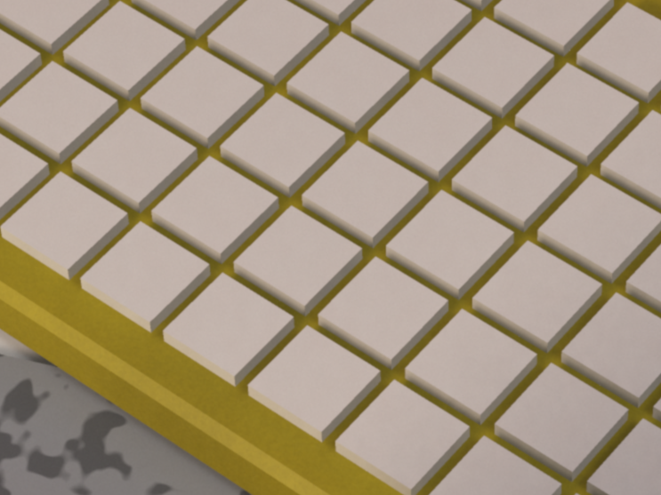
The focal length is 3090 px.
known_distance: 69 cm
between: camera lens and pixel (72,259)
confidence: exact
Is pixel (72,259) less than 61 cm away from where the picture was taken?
no
